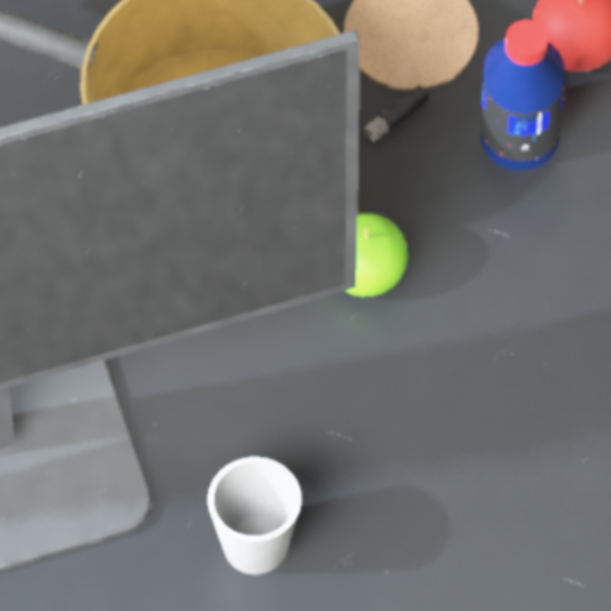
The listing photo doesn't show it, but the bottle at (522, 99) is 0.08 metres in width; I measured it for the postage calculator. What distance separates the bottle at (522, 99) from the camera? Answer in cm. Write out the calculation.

Physical size ≈ 8.0 cm (given)
Endpoints: (482, 93), (561, 98)
Size in pixels = √((561 − 482)² + (98 − 93)²) = 79 px
Focal length ≈ 5140 px
Distance = focal length × physical size / size in pixels = 5140 × 8.0 / 79 = 520.5 cm
